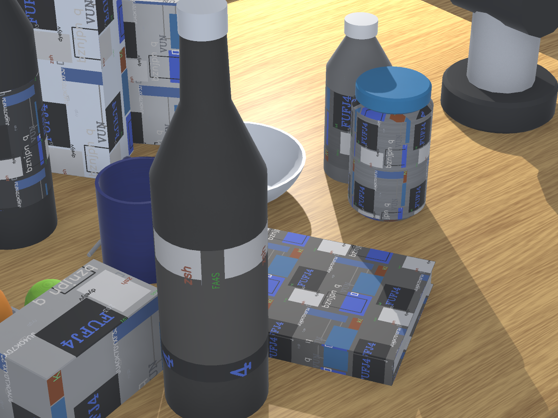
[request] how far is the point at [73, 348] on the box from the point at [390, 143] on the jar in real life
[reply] Approx. 34.5 cm
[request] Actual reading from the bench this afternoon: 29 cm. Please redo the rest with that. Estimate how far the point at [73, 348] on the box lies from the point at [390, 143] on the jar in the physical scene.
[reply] 29 cm
